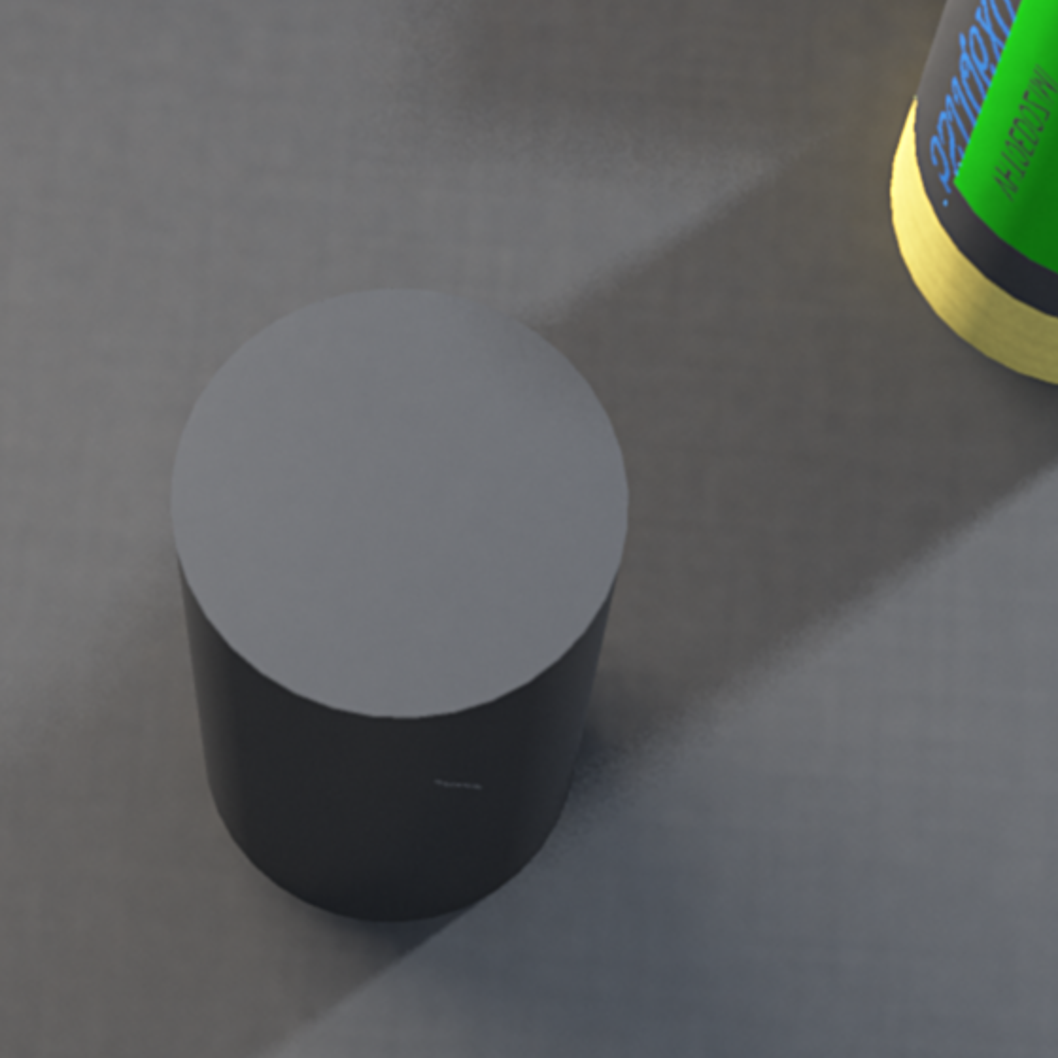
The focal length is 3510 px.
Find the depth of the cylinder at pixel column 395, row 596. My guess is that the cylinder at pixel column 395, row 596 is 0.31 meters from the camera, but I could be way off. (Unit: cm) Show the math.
Real size ≈ 3.7 cm
Edge pixels: (187, 633), (616, 575)
Size in the image = √((616 - 187)² + (633 - 575)²) = 433 px
Depth = focal length × real size / size in the image = 3510 × 3.7 / 433 = 30.0 cm
